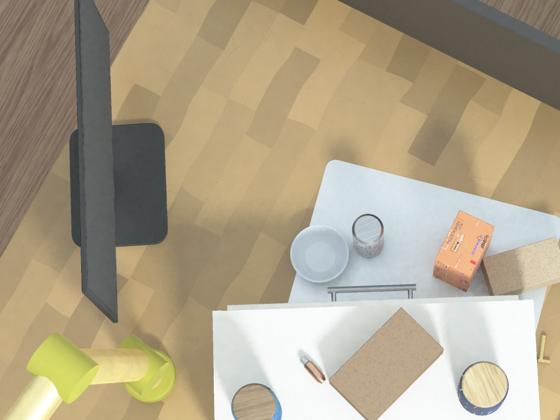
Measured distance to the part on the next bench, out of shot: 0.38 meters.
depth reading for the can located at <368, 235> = 2.99 meters.
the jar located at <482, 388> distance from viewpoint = 2.77 meters.
